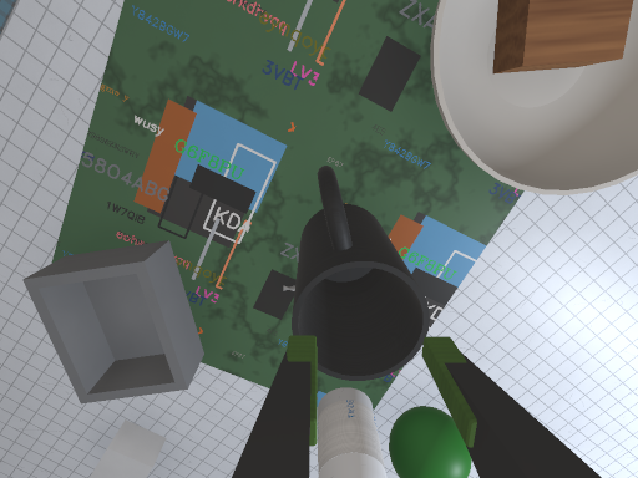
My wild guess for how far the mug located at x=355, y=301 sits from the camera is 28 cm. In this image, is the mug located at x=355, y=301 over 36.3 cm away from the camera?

no

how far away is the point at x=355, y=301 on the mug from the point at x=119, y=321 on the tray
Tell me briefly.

Around 19.5 cm.

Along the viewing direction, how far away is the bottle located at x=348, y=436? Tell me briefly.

Close to 26.7 cm.

